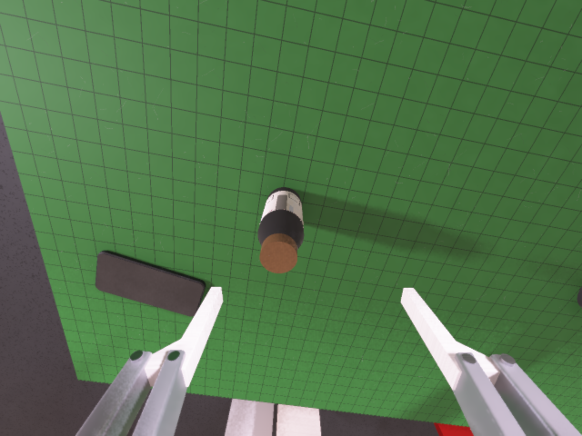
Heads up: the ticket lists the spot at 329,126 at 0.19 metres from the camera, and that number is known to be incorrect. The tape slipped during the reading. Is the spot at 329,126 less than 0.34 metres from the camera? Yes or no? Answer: yes
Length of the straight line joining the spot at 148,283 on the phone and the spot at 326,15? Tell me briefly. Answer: Around 0.386 metres, point to point.
